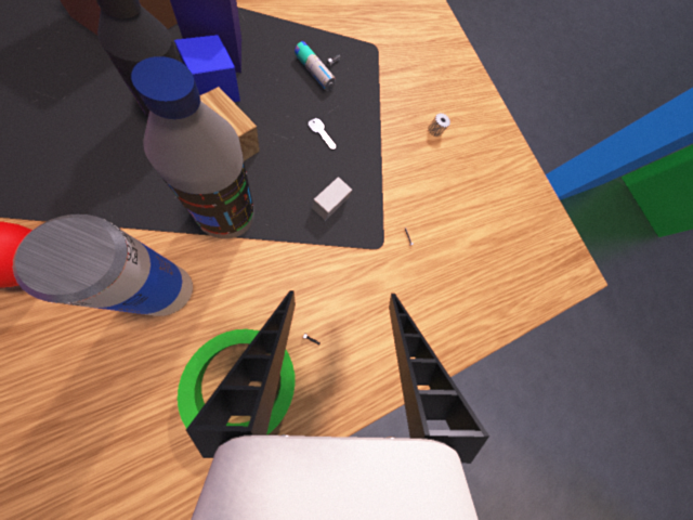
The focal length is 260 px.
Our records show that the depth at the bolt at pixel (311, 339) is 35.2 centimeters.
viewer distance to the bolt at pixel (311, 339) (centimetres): 35.2
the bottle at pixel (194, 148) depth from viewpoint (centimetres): 20.8
